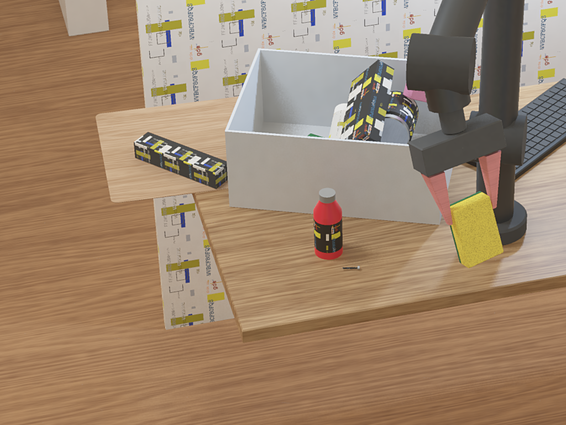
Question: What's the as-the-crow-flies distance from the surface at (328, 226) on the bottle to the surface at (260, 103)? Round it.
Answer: about 0.5 m

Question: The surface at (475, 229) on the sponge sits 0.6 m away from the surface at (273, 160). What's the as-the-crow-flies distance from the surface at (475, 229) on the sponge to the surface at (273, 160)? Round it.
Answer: 0.6 m

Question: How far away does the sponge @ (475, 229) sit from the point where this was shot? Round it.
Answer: about 3.5 m

